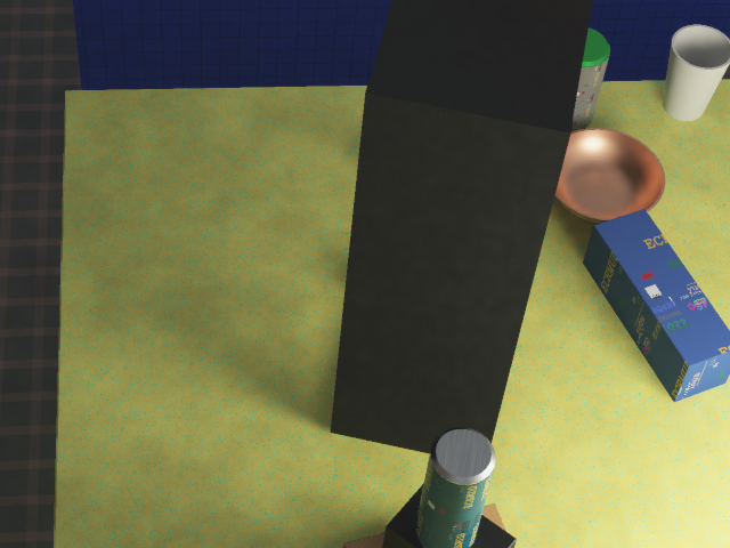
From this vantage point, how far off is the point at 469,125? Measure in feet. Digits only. 4.3
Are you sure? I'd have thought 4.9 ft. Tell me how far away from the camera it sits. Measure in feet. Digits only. 4.3
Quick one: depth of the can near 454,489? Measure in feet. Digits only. 4.3
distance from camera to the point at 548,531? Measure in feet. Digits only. 5.4
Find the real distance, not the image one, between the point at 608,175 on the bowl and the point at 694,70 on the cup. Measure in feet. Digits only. 0.5
